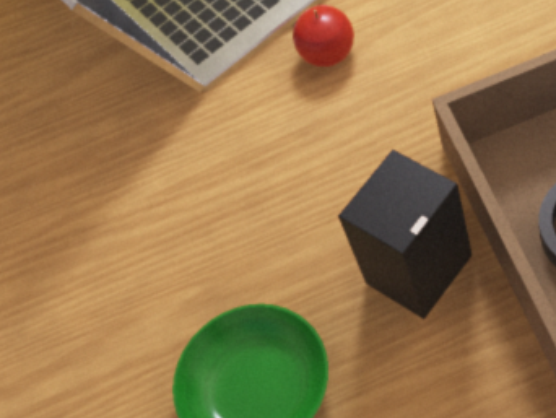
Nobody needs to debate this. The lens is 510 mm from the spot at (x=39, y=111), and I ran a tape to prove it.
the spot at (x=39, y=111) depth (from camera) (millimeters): 510
